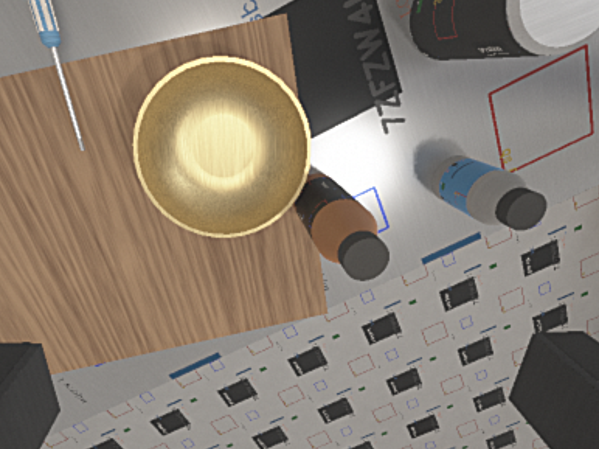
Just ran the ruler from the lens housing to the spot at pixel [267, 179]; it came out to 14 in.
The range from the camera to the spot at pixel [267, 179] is 14 in.
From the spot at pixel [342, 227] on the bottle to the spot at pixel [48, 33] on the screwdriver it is 10.2 in.
